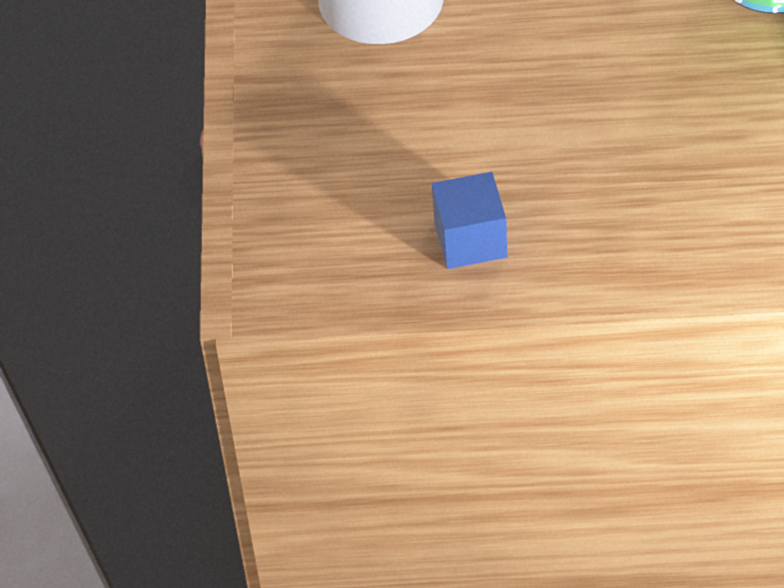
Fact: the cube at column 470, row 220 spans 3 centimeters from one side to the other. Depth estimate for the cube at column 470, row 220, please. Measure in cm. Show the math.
True size: about 3.0 cm (your figure)
Endpoints: (436, 226), (503, 213)
Size in pixels = sqrt((503 - 436)^2 + (226 - 213)^2) = 68 px
Focal length: about 2700 px
Distance = focal length * true size / size in pixels = 2700 * 3.0 / 68 = 119.1 cm
